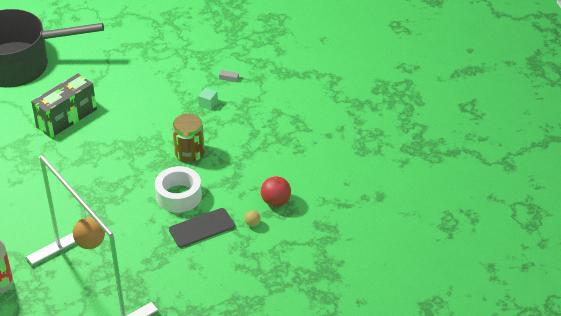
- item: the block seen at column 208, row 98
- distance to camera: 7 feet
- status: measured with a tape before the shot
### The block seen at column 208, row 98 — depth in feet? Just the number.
7

